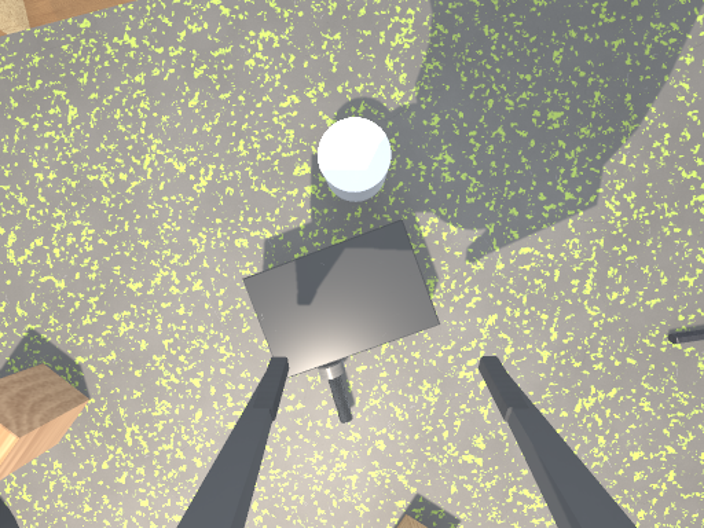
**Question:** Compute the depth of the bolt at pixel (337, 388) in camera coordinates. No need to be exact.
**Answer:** roughly 16 cm

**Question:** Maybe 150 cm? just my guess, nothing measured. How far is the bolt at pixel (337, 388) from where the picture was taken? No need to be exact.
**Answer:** roughly 16 cm

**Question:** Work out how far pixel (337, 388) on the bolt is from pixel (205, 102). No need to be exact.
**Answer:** roughly 19 cm

